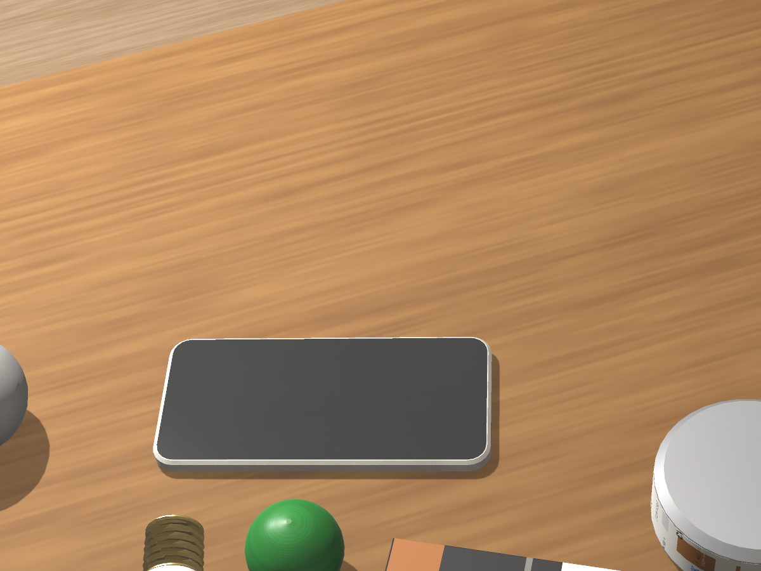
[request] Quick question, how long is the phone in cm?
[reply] Roughly 15.7 centimetres.
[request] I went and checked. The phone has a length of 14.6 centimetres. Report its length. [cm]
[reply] Based on your figure, 14.6 centimetres.
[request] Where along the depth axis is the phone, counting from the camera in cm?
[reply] That's 71.9 centimetres.
